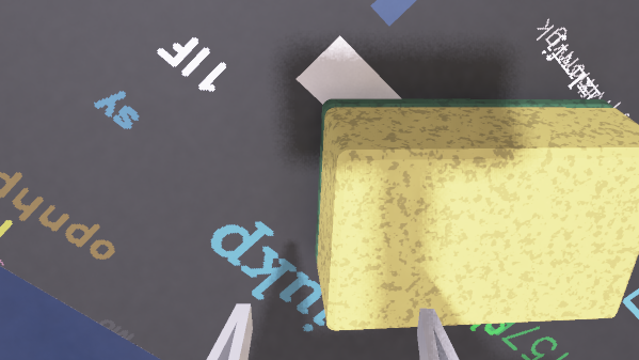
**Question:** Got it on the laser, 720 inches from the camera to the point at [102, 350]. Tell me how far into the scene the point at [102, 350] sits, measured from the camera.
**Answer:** It looks closer to 51 inches, so I'd double-check that 720 inches.

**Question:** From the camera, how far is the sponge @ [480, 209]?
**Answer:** about 6.5 inches

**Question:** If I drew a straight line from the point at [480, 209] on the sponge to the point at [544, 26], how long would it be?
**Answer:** about 2.4 inches

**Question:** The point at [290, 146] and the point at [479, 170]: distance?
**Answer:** about 2.4 inches

